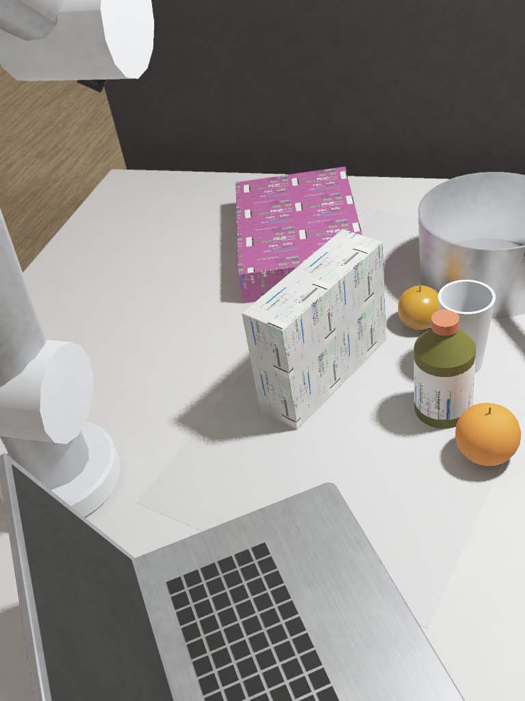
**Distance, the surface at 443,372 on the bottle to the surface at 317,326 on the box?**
~153 mm

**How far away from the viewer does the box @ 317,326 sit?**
~917 mm

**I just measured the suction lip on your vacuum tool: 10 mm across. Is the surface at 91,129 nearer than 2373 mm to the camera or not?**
nope

